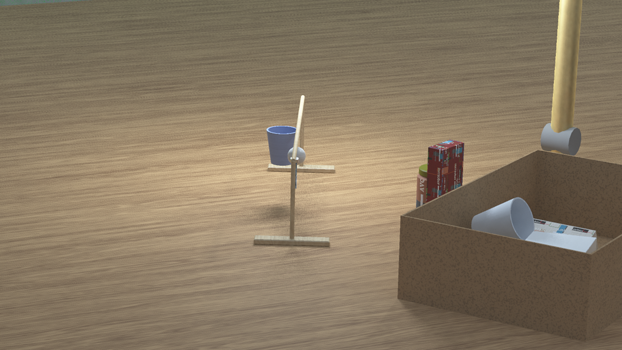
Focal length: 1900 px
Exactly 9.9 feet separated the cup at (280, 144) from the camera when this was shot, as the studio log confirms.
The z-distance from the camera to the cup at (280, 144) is 9.9 feet.
